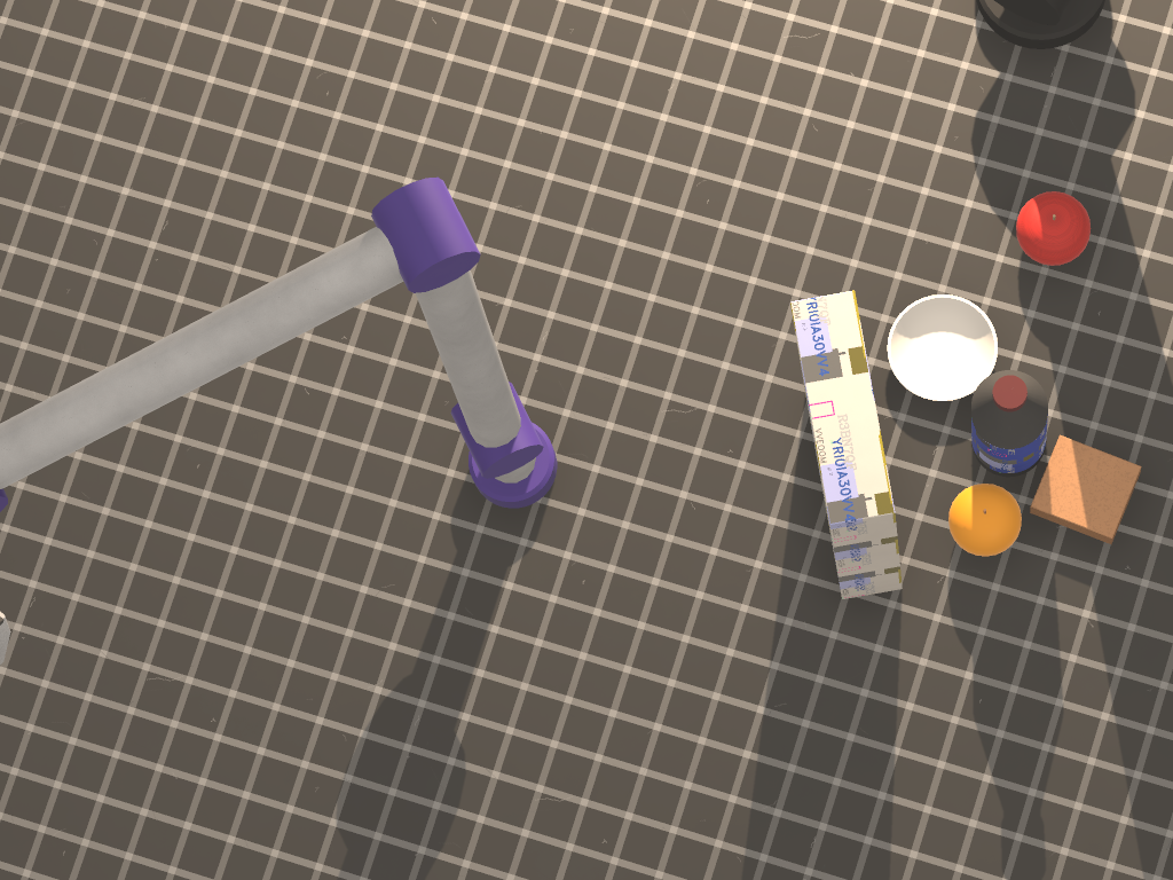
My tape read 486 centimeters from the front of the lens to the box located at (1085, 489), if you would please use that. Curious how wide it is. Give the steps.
Distance from the camera: about 486.0 cm (given)
Opposite edges: (1044, 473), (1126, 505)
Size in pixels = sqrt((1126 - 1044)^2 + (505 - 473)^2) = 88 px
Focal length: about 4300 px
Physical size = distance from the camera * size in pixels / focal length = 486.0 * 88 / 4300 = 9.9 cm
